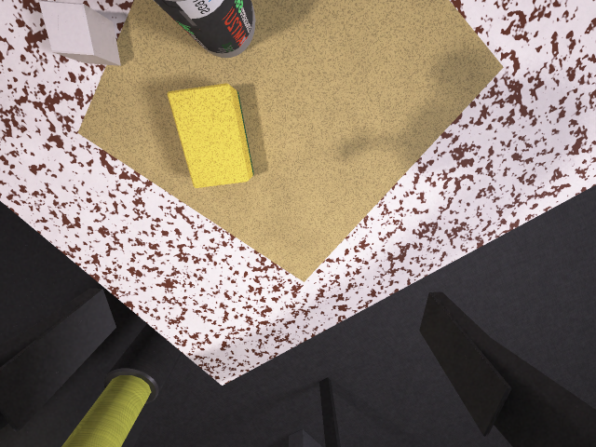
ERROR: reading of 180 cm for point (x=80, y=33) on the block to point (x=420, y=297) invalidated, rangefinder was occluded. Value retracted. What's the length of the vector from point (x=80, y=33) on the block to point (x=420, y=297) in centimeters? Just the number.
150.8

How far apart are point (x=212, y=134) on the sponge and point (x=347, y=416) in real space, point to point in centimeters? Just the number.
207.5

